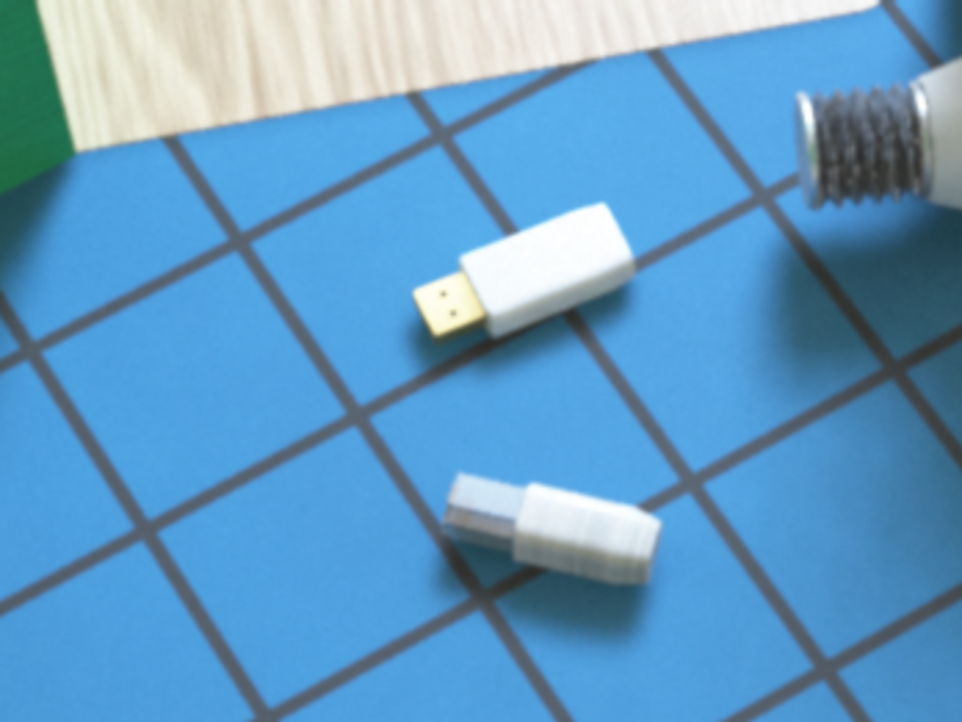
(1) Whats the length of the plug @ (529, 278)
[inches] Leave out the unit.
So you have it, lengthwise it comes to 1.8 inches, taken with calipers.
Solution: 1.8
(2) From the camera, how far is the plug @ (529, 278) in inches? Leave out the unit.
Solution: 30
